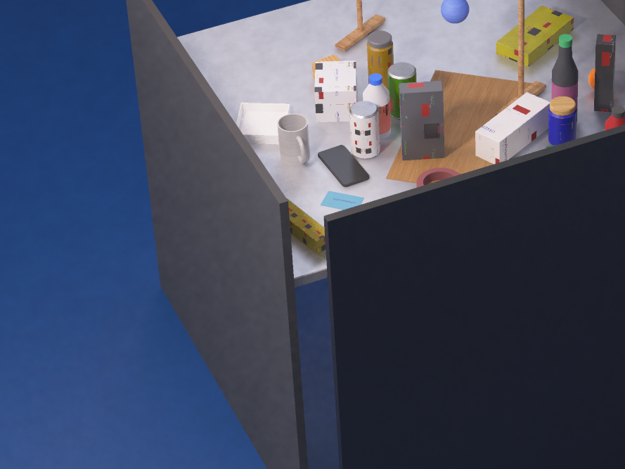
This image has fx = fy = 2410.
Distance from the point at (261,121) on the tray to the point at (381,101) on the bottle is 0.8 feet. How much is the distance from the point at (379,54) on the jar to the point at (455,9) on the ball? Straight line: 0.5 feet.
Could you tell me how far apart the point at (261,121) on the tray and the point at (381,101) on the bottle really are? Straight line: 0.8 feet.
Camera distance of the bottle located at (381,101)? It's 14.1 feet away.
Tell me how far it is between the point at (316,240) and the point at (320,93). Straight line: 1.2 feet.
